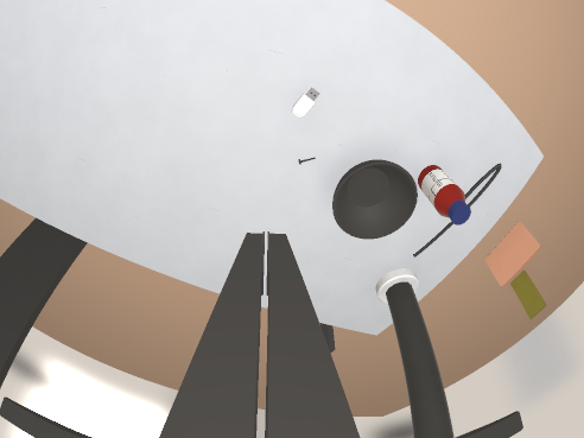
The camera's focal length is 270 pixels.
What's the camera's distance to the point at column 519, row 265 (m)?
about 1.39 m
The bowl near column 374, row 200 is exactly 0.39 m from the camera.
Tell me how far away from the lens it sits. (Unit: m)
0.39 m
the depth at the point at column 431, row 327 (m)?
about 2.207 m
